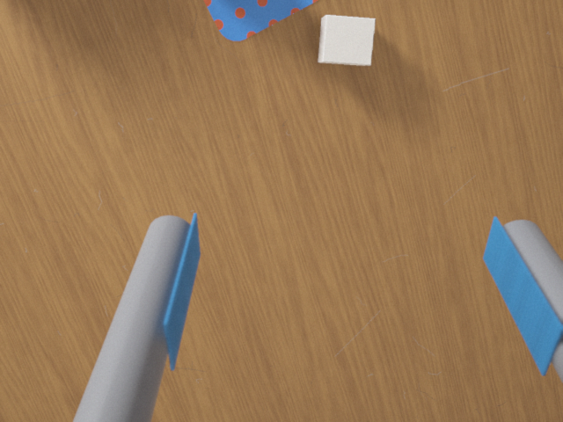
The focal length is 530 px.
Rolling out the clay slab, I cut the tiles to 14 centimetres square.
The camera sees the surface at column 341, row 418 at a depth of 35 centimetres.
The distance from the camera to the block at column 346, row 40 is 27 centimetres.
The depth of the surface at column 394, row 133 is 31 centimetres.
